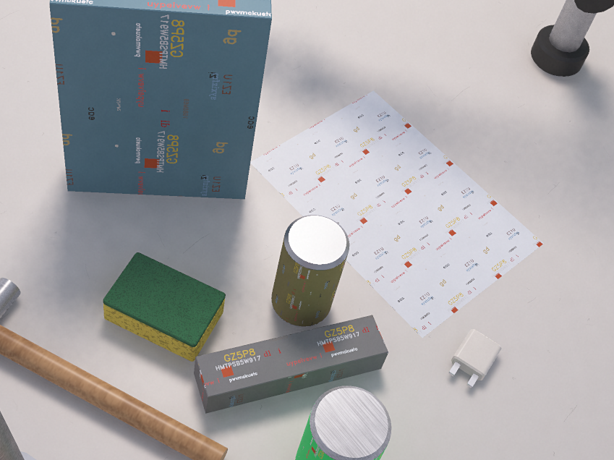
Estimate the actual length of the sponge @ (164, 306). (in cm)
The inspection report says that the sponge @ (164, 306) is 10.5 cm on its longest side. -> 10.5
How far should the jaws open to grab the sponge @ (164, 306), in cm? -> 7.3
